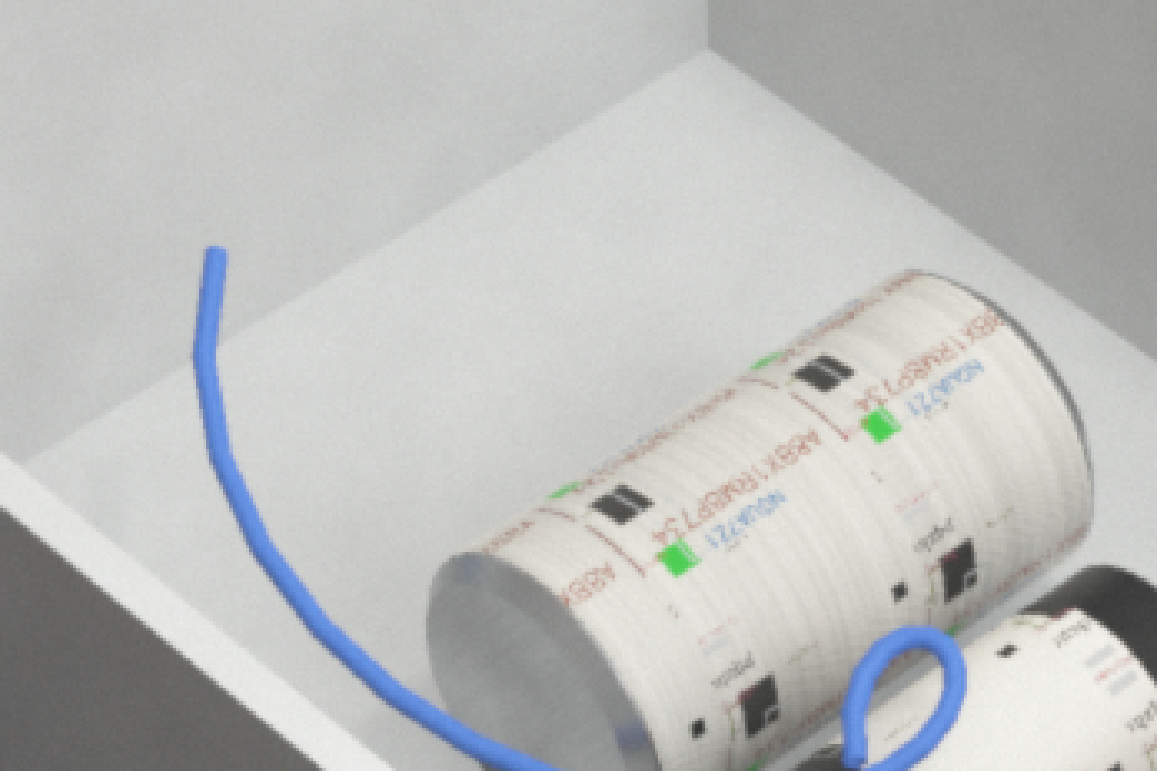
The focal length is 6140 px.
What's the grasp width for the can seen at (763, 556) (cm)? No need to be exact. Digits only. 6
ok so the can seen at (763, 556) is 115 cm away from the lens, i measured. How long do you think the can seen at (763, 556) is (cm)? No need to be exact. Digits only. 13
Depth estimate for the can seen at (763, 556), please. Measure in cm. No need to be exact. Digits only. 115
